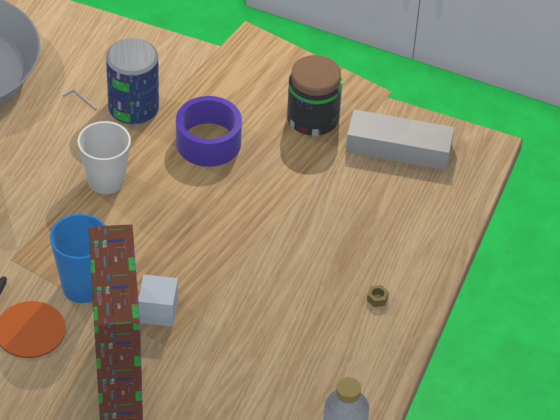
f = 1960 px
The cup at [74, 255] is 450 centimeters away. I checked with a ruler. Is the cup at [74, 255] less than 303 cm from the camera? no
